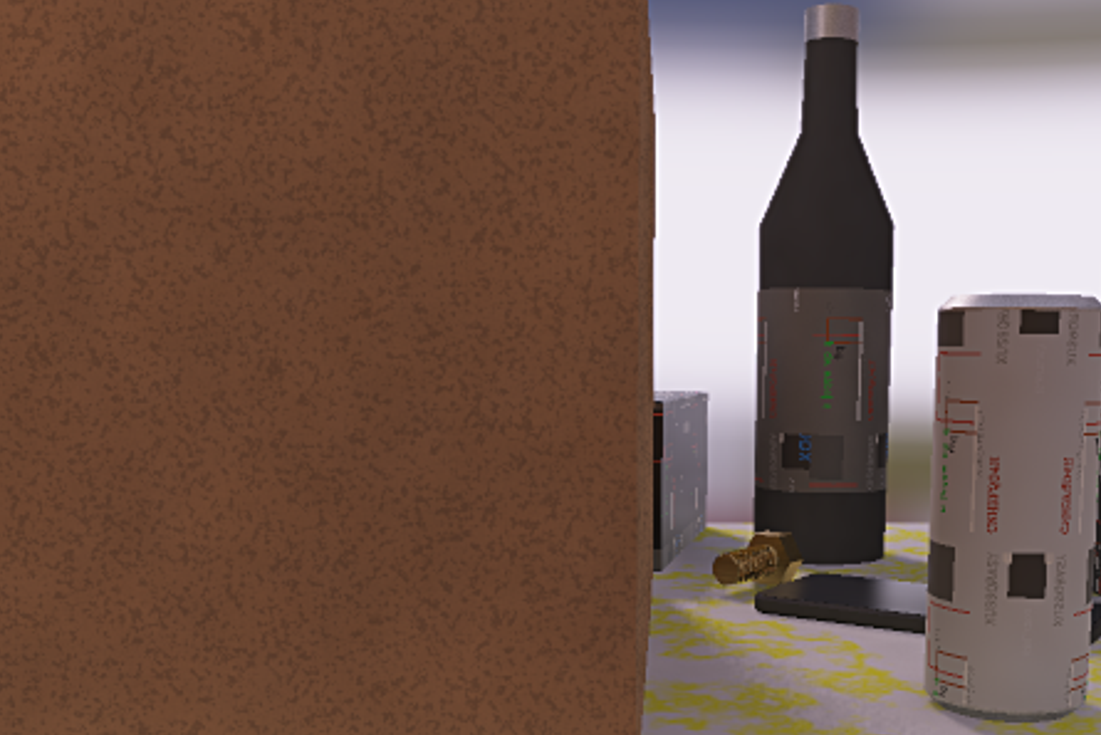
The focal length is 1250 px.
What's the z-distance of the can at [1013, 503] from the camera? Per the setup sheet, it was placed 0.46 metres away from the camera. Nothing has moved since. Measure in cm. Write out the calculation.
Distance = 46.0 cm (as stated)
There's nothing to calculate: the depth is 46.0 cm.
